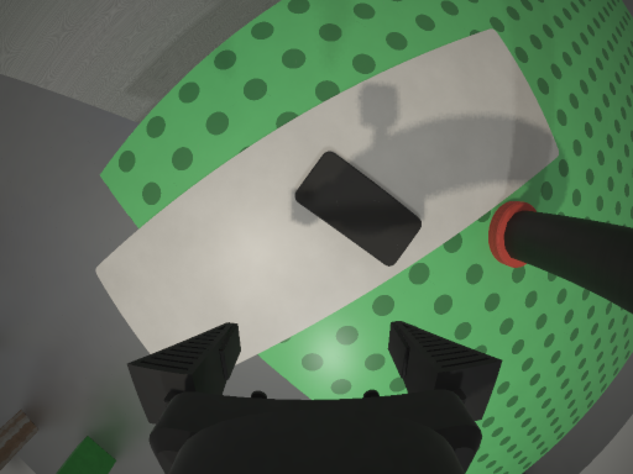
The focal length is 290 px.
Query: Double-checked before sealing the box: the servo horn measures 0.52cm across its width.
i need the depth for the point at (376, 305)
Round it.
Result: It's roughly 34cm from the lens.
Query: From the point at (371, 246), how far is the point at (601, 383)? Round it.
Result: 79cm or so.
